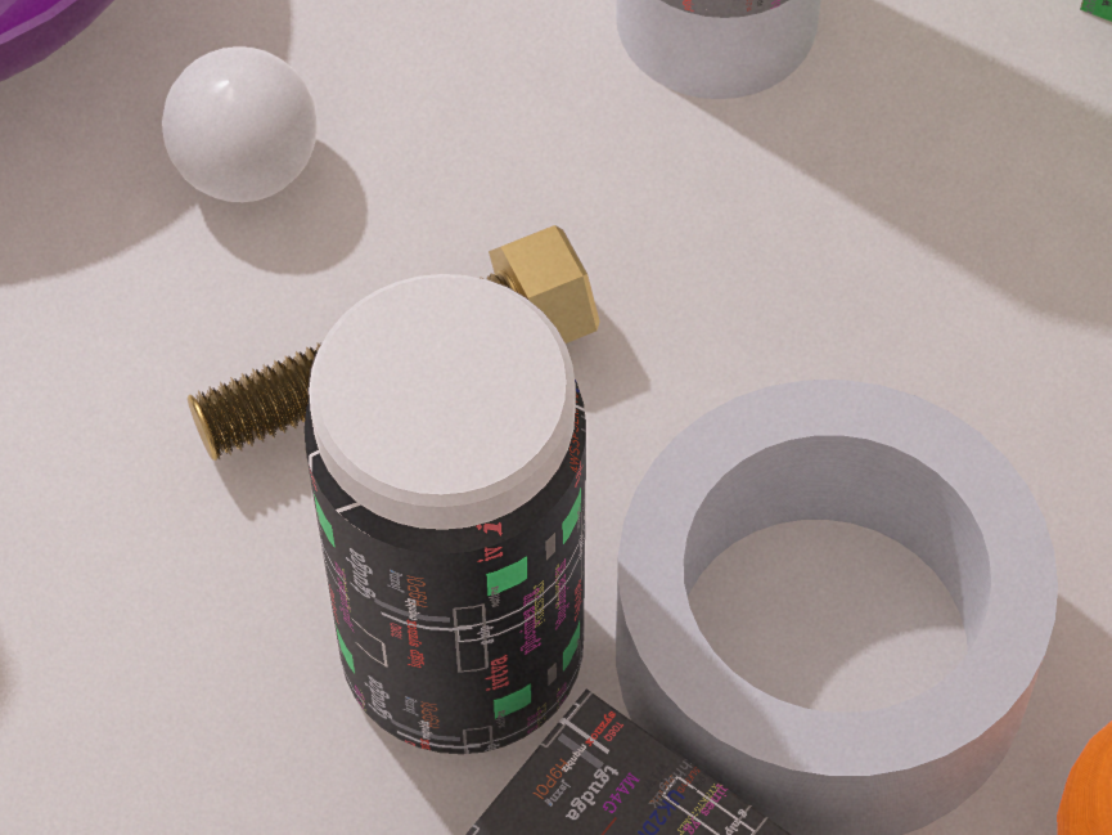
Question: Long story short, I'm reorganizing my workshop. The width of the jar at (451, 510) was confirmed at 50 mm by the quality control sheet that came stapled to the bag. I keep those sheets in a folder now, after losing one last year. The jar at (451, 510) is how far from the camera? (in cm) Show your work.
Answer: True size = 5.0 cm (given)
Opposite edges: (316, 513), (584, 513)
Size in pixels = 584 − 316 = 268 px
Focal length ≈ 2920 px
Distance from the camera = focal length × true size ÷ size in pixels = 2920 × 5.0 ÷ 268 = 54.5 cm
